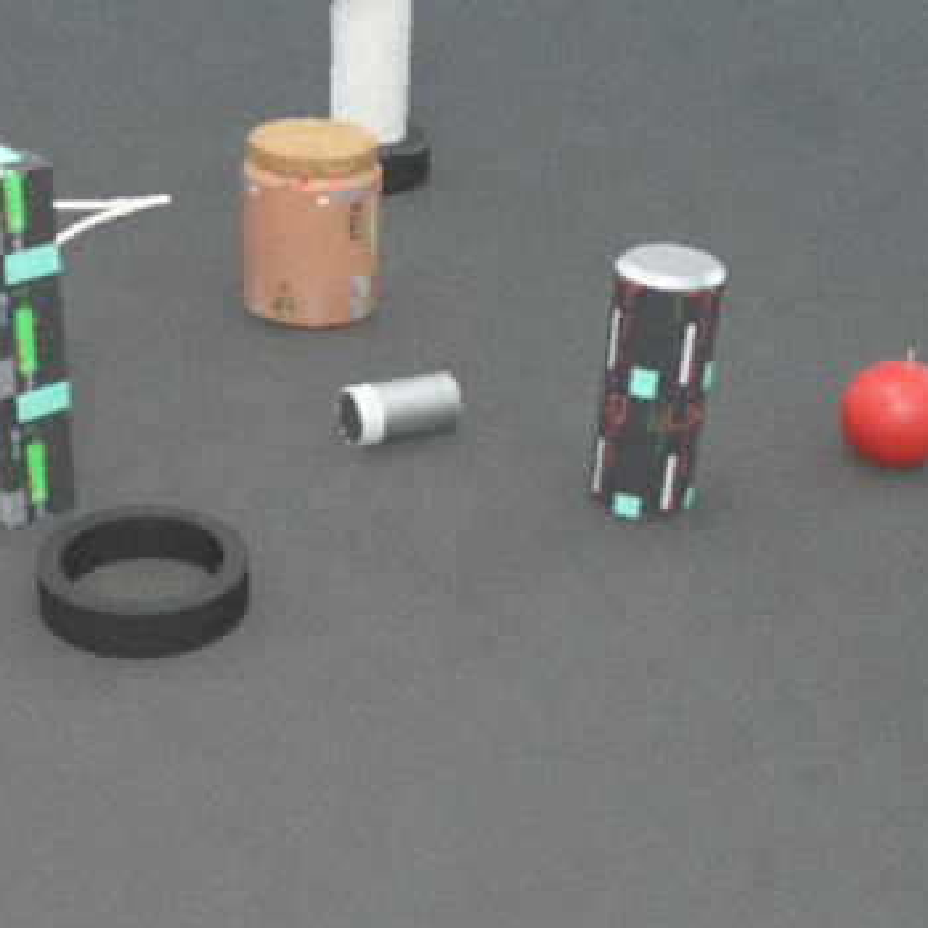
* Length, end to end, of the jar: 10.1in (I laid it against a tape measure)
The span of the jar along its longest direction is 10.1in.
